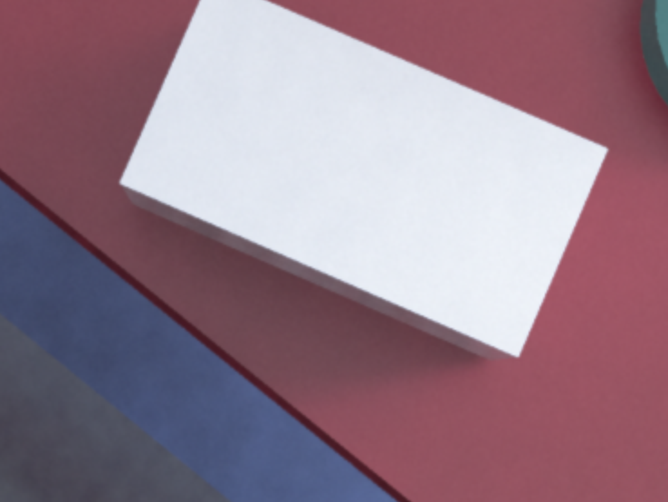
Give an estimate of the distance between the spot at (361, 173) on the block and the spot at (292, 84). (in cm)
2.3 cm

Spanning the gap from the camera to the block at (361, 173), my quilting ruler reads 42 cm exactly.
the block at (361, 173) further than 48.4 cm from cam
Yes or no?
no

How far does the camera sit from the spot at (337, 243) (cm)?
41.9 cm

